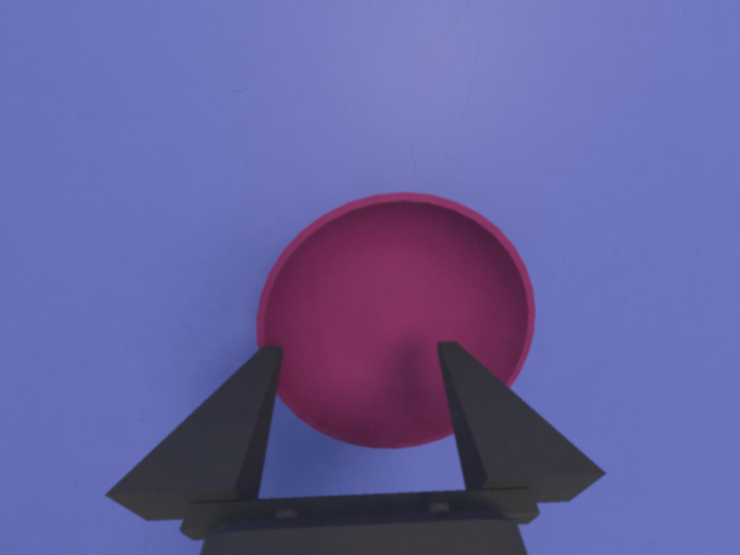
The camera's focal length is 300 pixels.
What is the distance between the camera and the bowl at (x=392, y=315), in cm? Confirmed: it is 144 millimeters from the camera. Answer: 14.4
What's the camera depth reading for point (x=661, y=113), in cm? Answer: 13
